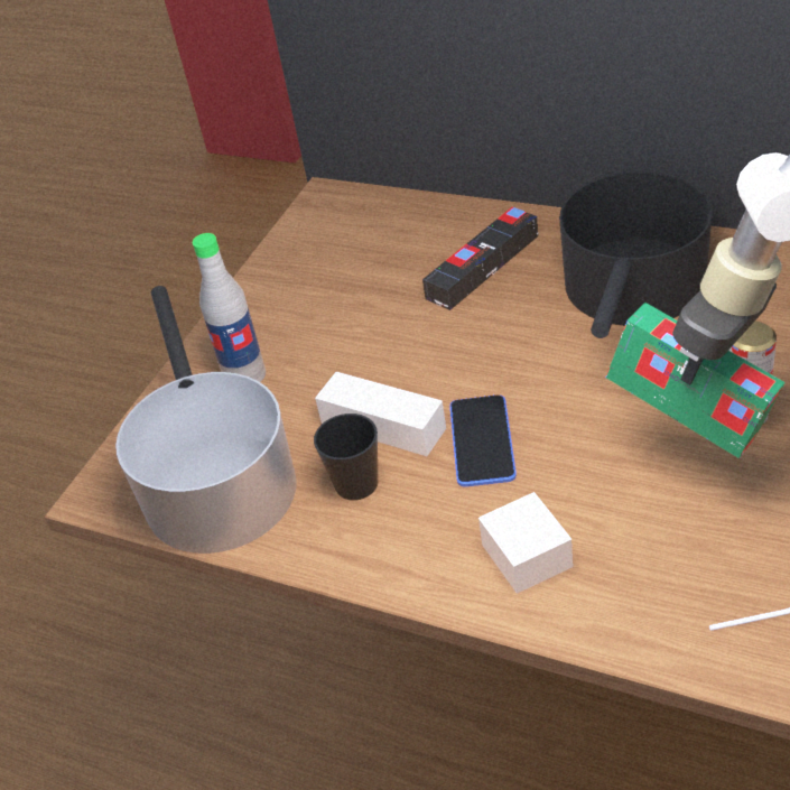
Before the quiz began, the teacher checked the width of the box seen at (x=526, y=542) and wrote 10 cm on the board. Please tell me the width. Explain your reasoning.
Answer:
Physical size = 10.0 cm (from the question)
No estimate is needed, so the answer is 10.0 cm.
